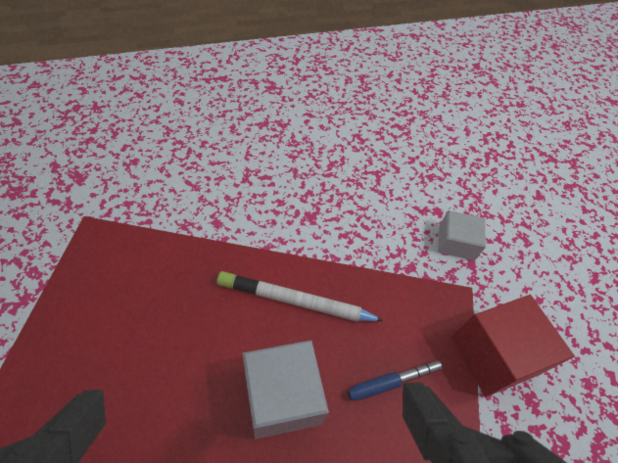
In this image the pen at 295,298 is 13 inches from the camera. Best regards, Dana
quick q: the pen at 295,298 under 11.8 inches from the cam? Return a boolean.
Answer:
False
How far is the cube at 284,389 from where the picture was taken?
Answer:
10.2 inches.
